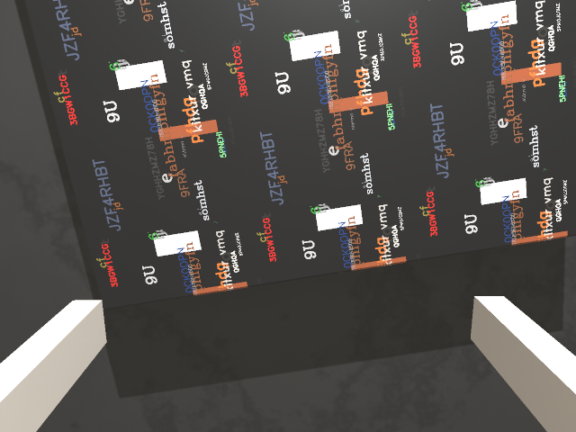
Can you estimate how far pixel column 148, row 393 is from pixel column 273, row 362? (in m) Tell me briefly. Straight-line distance, pixel column 273, row 362 to pixel column 148, row 393: 0.067 m.
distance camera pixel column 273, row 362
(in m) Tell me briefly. Seen from the camera, pixel column 273, row 362 lies at a depth of 0.225 m.
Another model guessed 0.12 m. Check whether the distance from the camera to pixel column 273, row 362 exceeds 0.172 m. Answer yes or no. yes
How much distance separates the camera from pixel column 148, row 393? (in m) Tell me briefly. Relative to the camera, pixel column 148, row 393 sits at a depth of 0.227 m.
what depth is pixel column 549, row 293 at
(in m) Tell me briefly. Pixel column 549, row 293 has a depth from the camera of 0.219 m.
